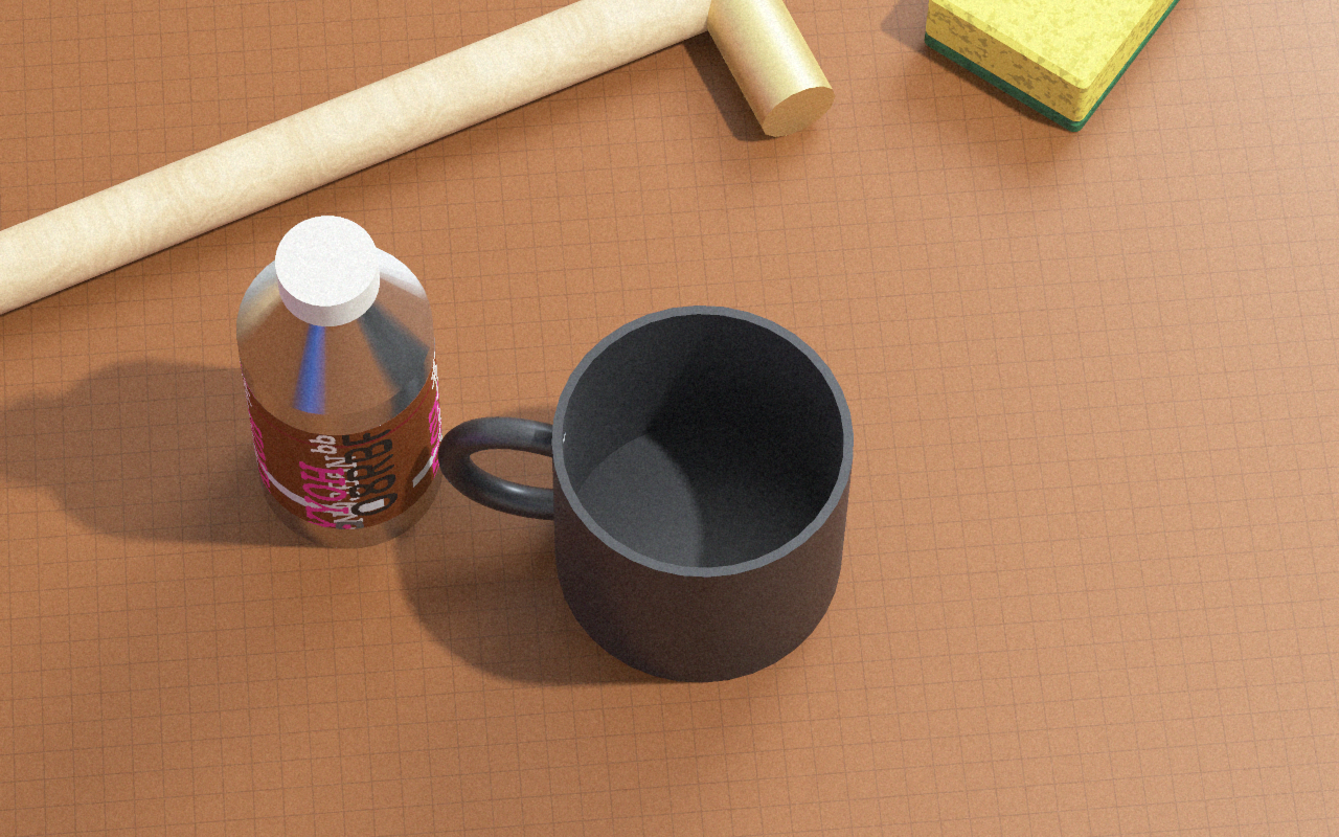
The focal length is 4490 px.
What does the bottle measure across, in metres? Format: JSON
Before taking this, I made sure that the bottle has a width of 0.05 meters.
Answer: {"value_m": 0.05}
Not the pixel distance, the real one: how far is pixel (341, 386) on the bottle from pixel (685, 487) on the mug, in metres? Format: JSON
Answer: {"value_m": 0.12}
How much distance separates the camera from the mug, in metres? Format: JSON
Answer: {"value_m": 1.23}
